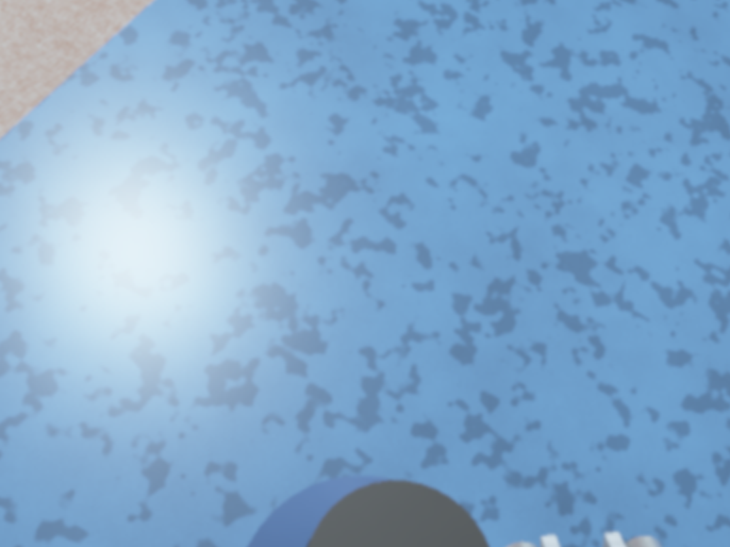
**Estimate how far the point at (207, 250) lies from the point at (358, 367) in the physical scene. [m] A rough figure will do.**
Roughly 0.06 m in a straight line.

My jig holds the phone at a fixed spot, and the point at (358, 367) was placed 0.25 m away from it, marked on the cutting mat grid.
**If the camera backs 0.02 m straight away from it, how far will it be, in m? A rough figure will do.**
That would be 0.27 m.

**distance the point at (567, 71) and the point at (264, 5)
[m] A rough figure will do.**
I get 0.12 m.

